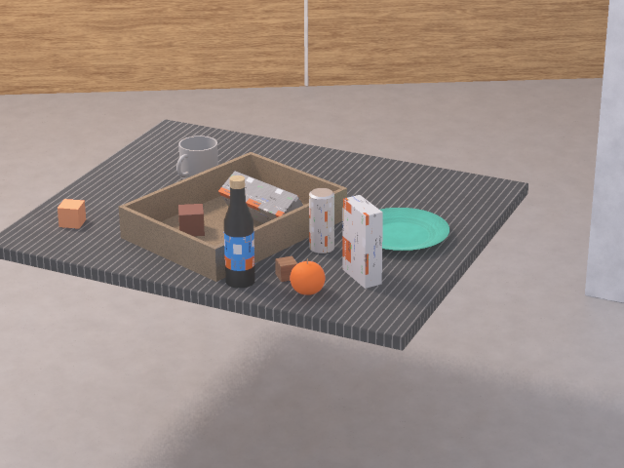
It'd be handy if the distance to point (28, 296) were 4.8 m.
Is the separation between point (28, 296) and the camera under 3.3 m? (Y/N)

N.

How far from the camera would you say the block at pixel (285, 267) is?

Approximately 3.06 m.

